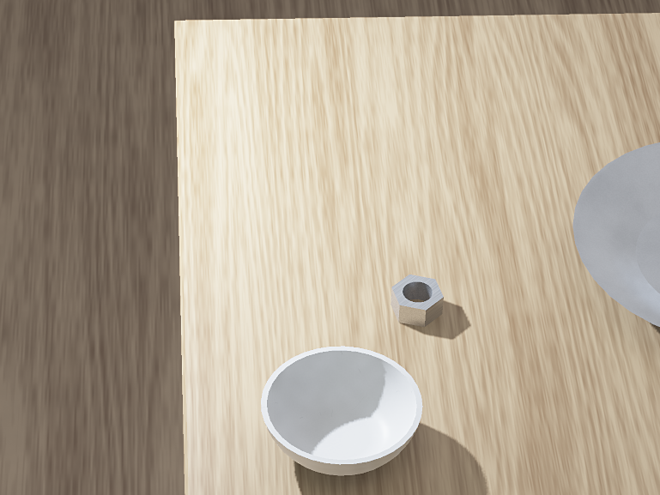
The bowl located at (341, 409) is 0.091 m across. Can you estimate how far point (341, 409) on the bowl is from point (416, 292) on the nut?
I get 0.11 m.
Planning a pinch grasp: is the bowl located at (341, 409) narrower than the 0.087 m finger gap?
no
